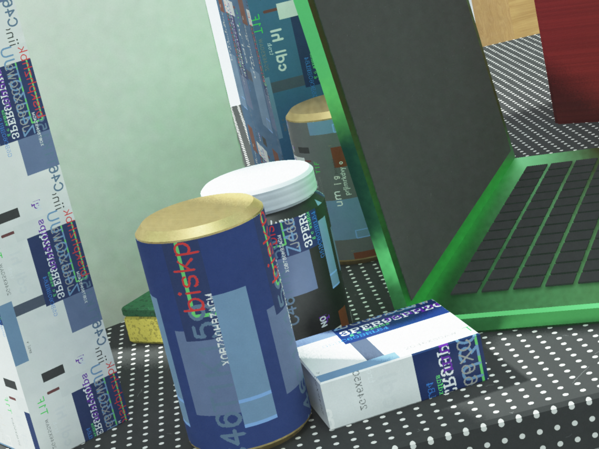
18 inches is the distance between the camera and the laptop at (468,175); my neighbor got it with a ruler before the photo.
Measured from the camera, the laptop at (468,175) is 18 inches away.
